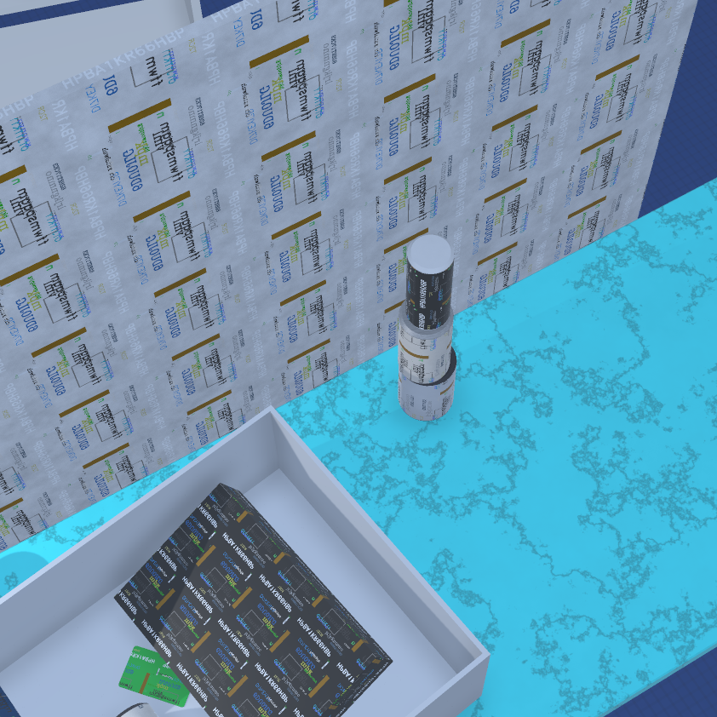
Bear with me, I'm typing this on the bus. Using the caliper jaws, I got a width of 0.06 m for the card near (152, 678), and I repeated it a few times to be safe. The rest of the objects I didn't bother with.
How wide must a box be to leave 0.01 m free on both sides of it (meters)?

0.08 m

